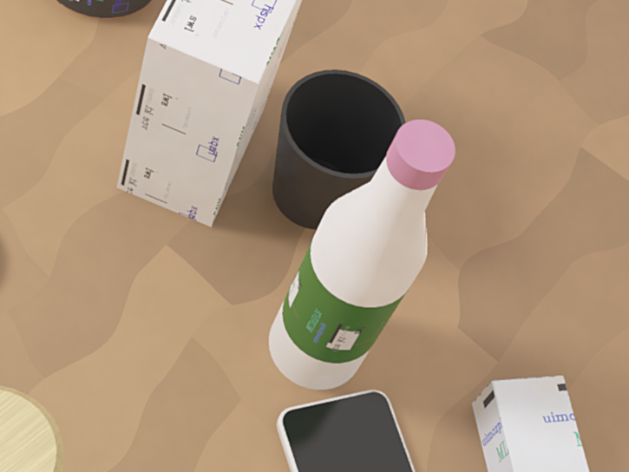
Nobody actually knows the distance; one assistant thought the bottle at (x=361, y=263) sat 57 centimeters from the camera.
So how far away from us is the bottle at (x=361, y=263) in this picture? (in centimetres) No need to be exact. about 73 centimeters
